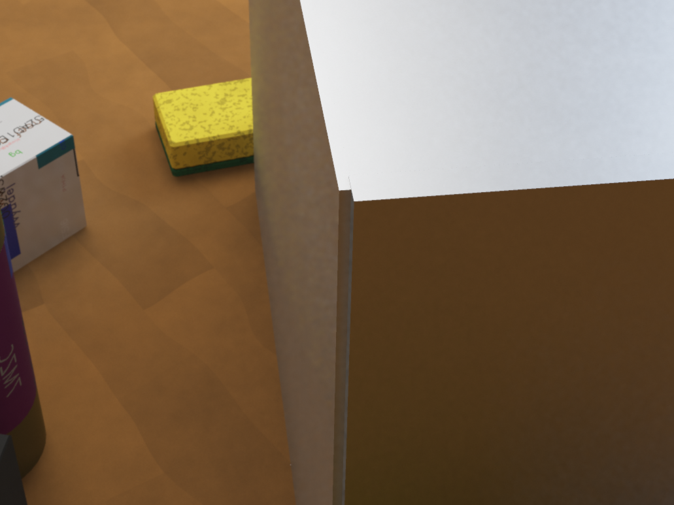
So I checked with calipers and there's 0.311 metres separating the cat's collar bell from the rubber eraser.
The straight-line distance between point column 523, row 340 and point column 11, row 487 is 0.306 metres.
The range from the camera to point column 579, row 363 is 0.431 metres.
